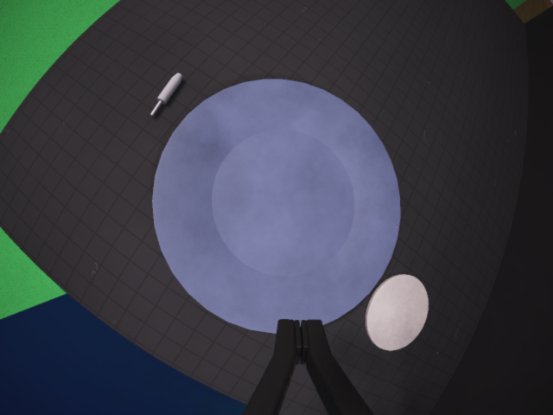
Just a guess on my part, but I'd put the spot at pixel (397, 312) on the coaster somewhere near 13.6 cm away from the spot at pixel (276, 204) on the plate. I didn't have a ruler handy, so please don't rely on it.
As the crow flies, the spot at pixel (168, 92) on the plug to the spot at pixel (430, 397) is 50.6 cm.
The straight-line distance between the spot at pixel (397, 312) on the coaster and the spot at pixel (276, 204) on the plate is 18.7 cm.
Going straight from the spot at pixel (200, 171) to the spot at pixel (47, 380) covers 51.6 cm.
